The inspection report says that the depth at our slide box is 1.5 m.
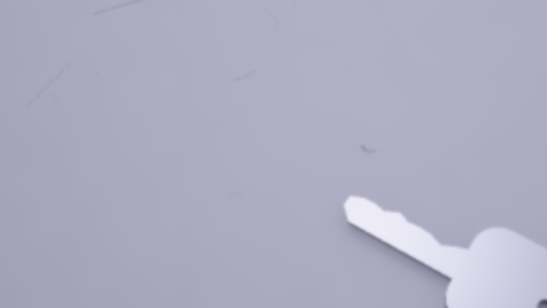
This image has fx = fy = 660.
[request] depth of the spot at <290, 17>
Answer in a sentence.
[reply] The scene depth at the spot at <290, 17> is 0.19 m.
